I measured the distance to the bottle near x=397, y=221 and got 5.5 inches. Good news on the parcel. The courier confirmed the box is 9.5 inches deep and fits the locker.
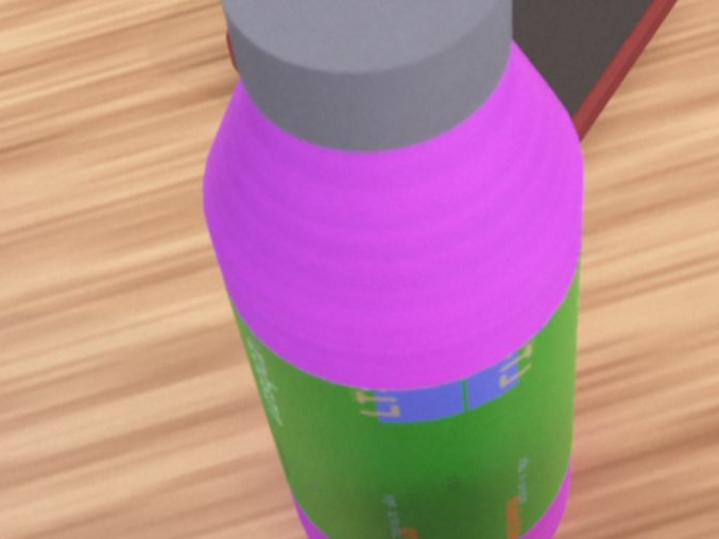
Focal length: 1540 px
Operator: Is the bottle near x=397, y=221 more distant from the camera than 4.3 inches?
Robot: Yes
